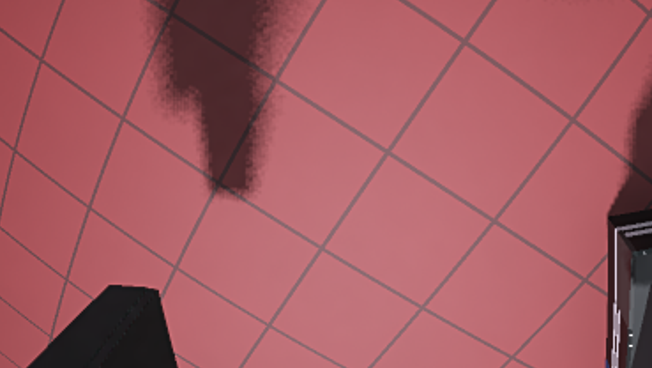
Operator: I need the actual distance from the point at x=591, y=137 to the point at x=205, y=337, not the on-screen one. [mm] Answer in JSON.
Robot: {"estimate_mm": 122}
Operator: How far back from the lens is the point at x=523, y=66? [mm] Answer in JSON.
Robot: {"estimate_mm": 111}
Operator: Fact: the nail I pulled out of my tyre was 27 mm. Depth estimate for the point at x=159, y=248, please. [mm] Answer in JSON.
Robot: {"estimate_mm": 147}
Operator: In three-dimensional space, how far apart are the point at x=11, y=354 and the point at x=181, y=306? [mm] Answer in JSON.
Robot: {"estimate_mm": 94}
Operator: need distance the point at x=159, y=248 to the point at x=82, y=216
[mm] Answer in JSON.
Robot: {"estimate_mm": 27}
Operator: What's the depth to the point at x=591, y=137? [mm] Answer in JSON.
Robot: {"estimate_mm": 114}
